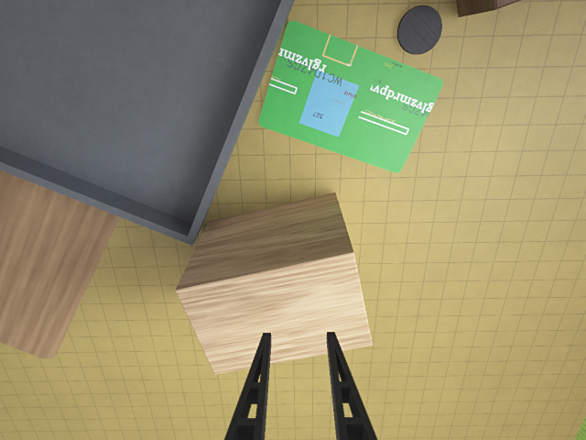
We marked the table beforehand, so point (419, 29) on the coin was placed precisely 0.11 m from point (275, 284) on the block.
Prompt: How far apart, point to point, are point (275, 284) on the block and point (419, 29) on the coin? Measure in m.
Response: 0.11

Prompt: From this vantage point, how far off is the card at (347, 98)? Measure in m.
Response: 0.15

